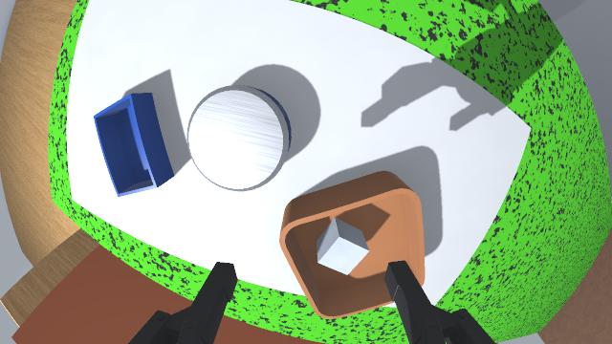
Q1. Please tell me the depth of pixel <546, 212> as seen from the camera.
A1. approx. 23.1 cm

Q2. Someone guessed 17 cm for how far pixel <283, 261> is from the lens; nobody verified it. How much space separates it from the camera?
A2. approx. 24 cm

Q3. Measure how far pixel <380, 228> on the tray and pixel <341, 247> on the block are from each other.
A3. approx. 5.8 cm

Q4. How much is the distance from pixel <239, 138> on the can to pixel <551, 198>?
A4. approx. 48.6 cm

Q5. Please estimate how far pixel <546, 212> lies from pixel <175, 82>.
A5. approx. 57.7 cm

